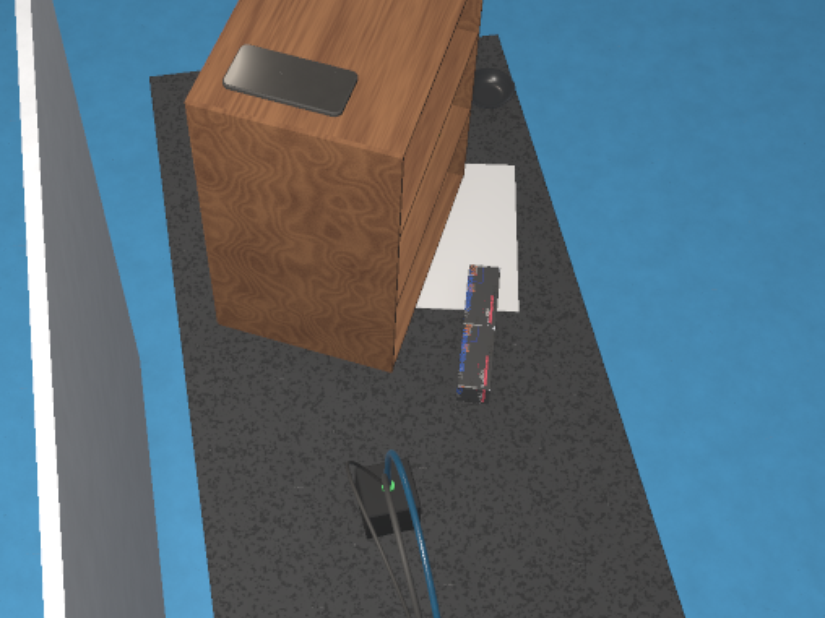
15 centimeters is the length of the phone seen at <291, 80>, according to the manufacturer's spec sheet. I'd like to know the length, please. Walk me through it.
Physical size ≈ 15.0 cm (as stated)
Answer: 15.0 cm
